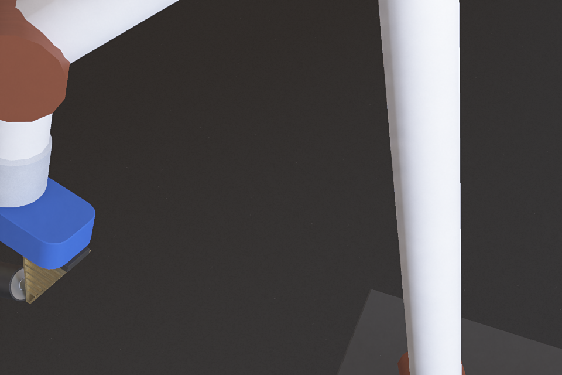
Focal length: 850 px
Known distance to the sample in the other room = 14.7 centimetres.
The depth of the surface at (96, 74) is 259.4 centimetres.
